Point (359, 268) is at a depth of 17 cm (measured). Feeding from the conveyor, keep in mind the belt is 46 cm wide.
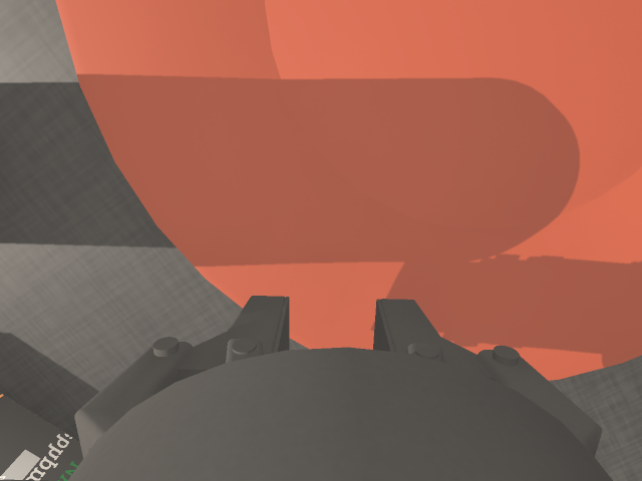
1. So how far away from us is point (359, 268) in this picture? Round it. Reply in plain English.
The stated value is 17 cm.
